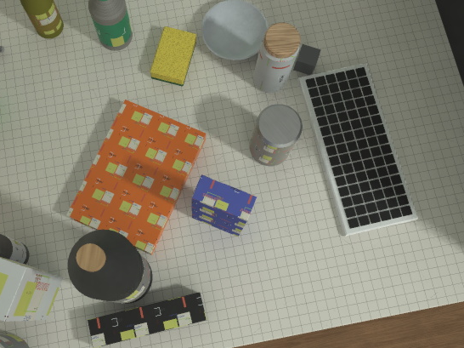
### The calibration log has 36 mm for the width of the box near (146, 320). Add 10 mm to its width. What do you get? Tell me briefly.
That would be 46 mm.

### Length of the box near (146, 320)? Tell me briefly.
The span of the box near (146, 320) along its longest direction is 150 mm.

